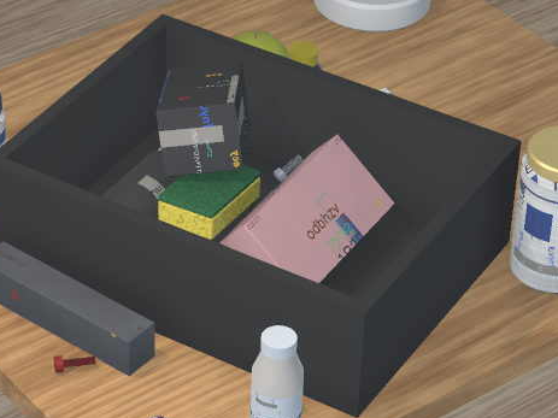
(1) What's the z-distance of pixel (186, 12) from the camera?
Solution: 2.52 metres
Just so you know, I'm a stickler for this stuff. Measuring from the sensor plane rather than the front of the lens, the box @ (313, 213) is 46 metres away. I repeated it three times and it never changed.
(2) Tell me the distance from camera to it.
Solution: 46 metres can't be right. It looks like about 2.12 metres.
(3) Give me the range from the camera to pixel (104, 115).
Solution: 2.23 metres
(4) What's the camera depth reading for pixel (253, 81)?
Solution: 2.26 metres
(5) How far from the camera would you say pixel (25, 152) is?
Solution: 2.12 metres
